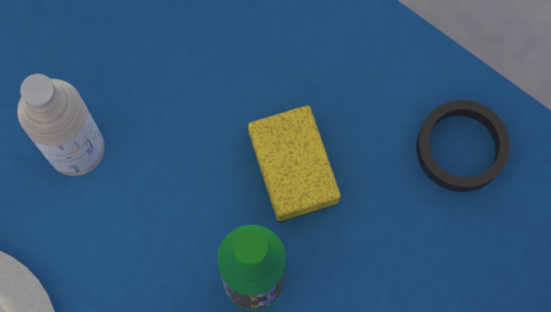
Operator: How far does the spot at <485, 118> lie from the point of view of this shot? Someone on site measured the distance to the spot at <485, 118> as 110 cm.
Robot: 110 cm
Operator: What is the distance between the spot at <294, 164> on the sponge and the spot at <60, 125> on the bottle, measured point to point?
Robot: 25 cm
